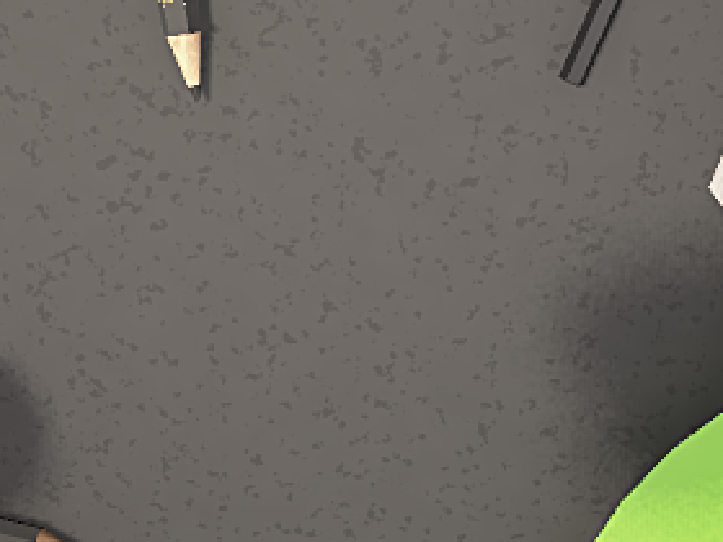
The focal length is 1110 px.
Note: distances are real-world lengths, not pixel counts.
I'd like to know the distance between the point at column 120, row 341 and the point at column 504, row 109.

~11.9 cm

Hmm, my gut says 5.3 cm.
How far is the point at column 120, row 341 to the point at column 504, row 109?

~11.9 cm

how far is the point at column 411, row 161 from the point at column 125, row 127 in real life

~7.1 cm

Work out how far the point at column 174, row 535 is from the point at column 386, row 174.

~12.4 cm

